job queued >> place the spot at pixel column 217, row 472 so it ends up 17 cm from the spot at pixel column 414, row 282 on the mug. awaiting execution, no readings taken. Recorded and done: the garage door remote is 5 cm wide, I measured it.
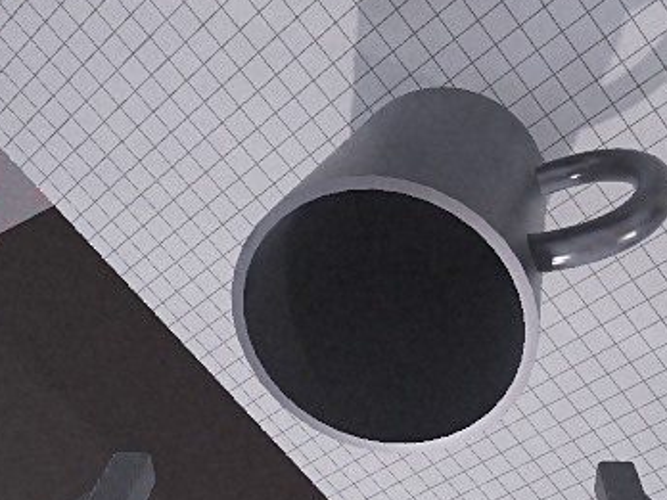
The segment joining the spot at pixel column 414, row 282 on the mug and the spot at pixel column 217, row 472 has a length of 58.1 cm.
